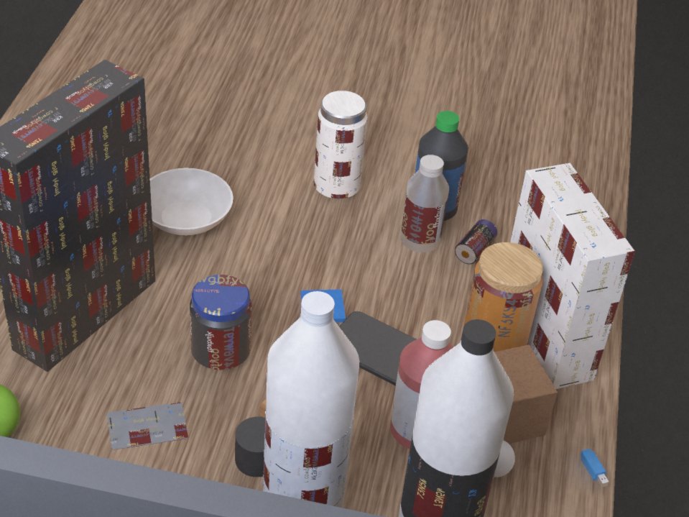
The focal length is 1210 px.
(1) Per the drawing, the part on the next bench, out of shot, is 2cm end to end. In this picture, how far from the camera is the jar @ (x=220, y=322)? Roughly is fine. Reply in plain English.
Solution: I'd estimate 139cm.
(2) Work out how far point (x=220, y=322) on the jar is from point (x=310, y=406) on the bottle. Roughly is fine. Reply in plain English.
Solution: Estimated: 28cm.
